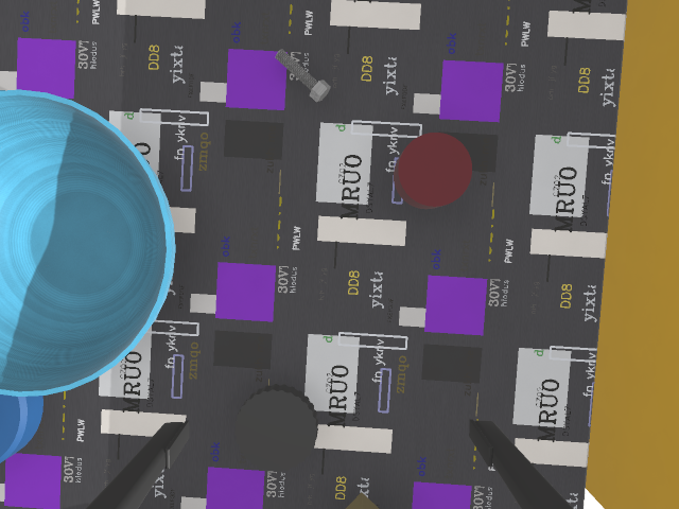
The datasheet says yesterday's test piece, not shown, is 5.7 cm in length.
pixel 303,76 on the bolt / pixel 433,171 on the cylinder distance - 11 cm
